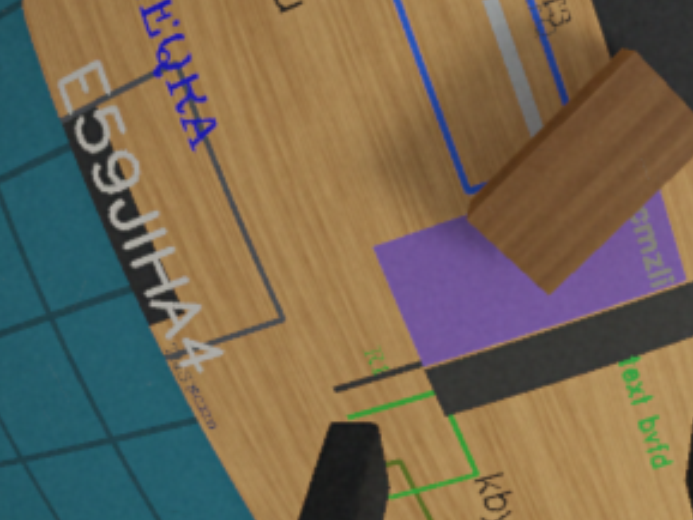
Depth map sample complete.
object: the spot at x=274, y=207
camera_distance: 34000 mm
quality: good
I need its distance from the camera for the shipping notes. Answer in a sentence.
That 34000 mm doesn't fit this picture. I'd estimate 260 mm.

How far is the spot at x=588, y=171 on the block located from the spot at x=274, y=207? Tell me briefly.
About 109 mm apart.

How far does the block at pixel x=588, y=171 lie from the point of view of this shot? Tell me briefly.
209 mm.

